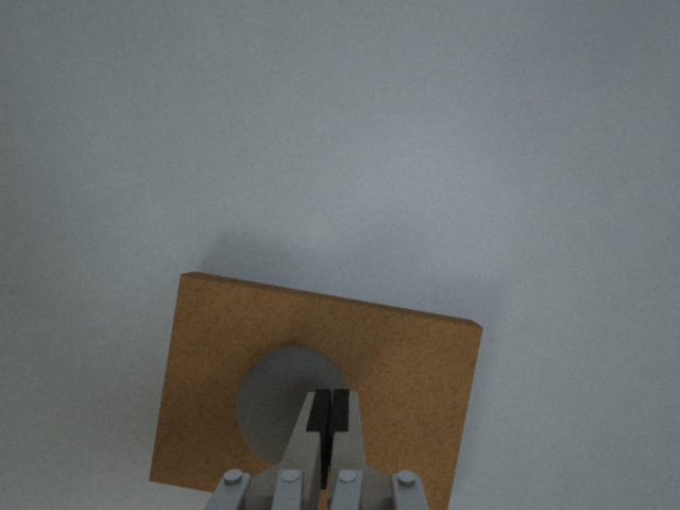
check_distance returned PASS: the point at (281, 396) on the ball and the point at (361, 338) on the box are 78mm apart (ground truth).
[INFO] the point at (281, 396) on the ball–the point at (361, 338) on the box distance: 78mm
